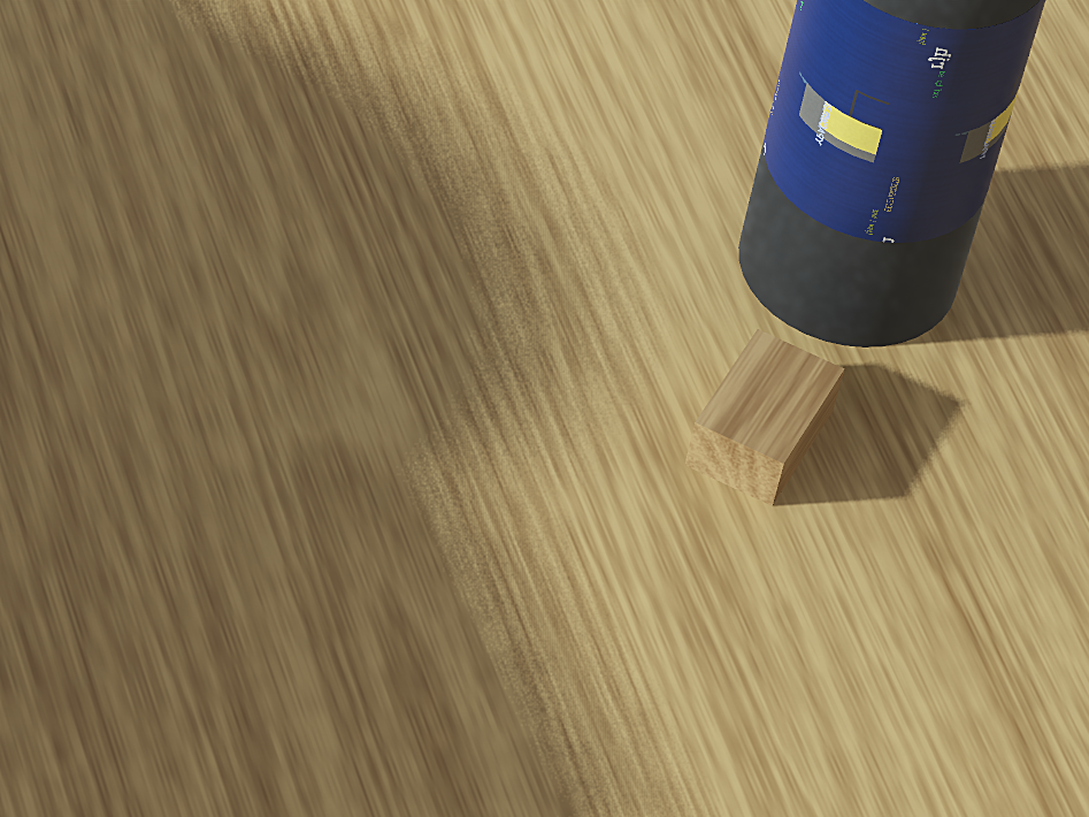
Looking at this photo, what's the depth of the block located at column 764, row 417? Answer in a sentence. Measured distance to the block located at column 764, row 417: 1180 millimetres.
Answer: The stated value is 1180 millimetres.
